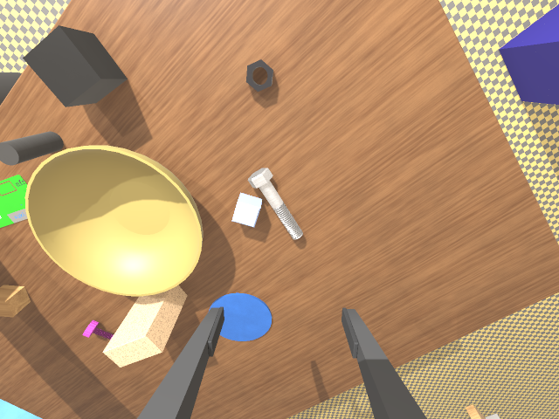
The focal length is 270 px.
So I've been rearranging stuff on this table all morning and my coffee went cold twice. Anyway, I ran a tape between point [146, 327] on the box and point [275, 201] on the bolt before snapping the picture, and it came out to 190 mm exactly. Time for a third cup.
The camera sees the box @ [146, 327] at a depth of 286 mm.
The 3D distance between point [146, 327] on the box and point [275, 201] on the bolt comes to 190 mm.
